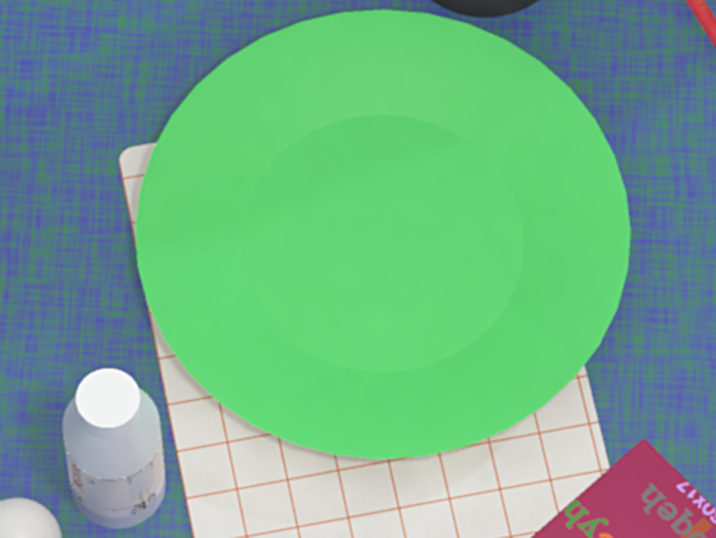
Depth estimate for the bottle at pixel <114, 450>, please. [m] It's 2.06 m away.
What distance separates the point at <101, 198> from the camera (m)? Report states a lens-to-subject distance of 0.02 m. I think there's been a mix-up: it looks like 2.21 m, not 0.02 m.
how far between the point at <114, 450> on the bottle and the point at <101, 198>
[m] About 0.2 m, straight-line.
